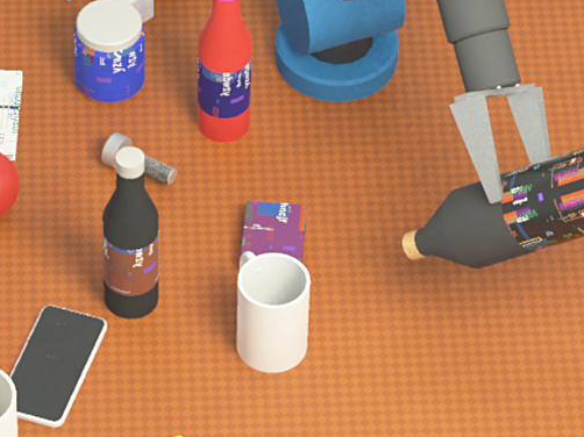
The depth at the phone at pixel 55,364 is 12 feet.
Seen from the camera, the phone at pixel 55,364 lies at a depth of 12 feet.
